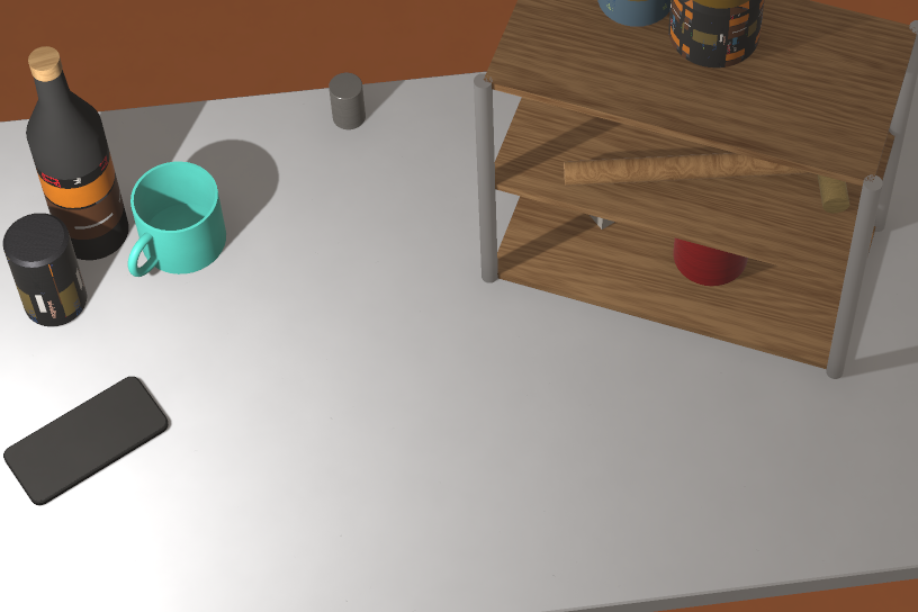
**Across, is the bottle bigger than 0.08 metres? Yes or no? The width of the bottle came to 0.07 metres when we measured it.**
no

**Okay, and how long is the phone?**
~0.15 metres

